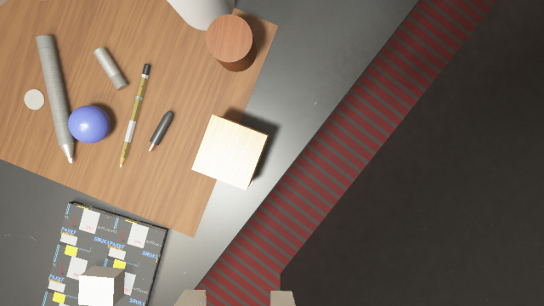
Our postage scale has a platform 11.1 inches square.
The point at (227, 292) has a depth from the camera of 55.5 inches.
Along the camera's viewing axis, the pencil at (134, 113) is 16.5 inches out.
